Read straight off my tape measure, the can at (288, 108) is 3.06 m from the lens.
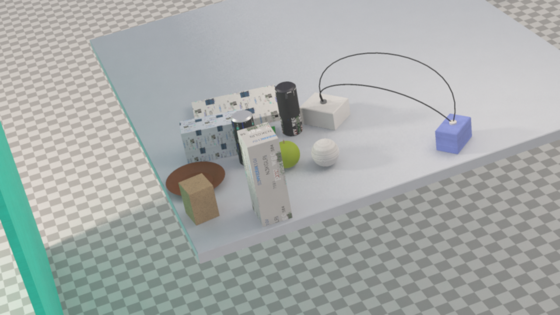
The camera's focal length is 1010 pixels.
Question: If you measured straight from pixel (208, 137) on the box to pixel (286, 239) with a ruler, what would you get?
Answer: 1.2 m

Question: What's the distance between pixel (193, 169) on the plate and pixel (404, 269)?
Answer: 1.18 m

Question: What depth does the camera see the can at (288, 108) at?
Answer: 3.06 m

